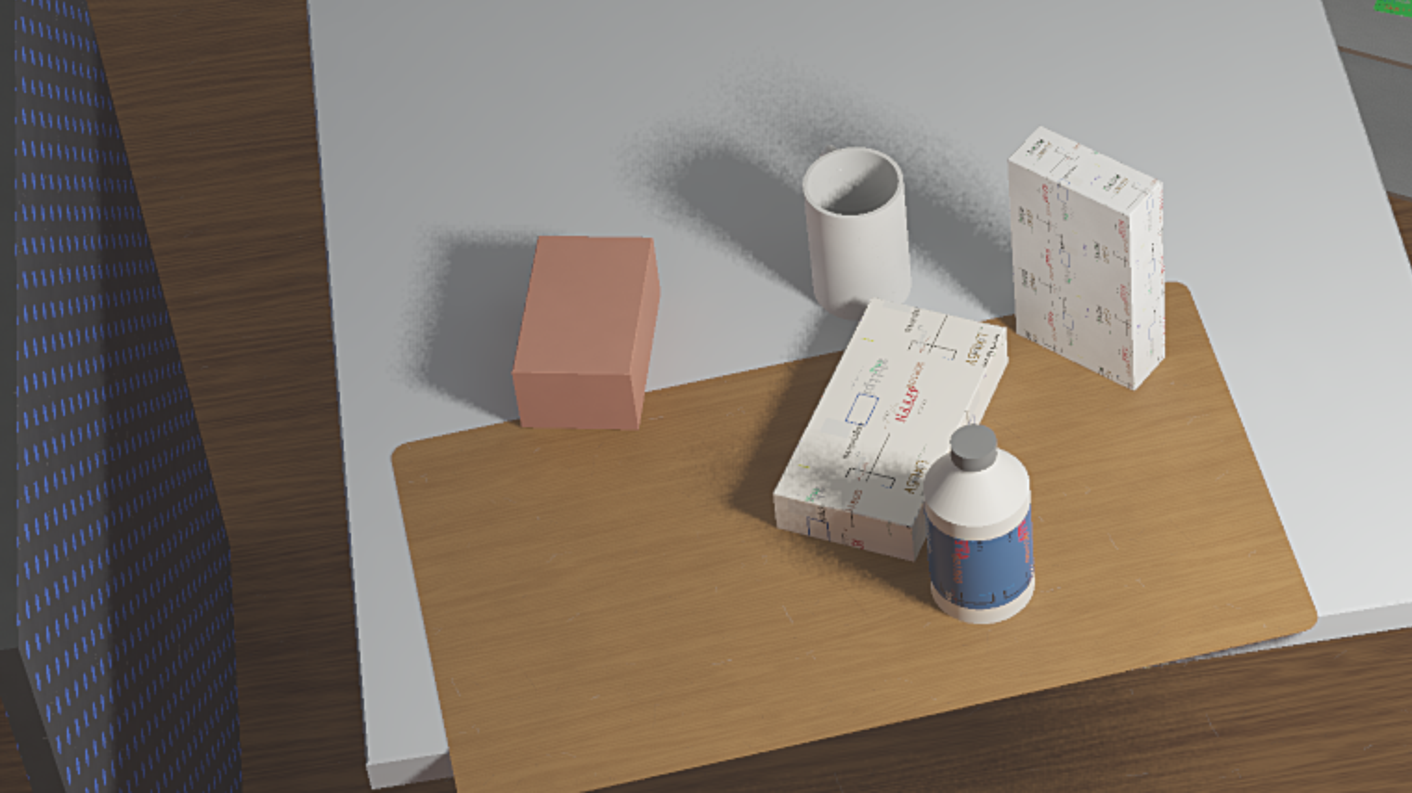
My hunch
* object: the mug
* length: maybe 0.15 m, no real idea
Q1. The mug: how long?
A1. 0.11 m

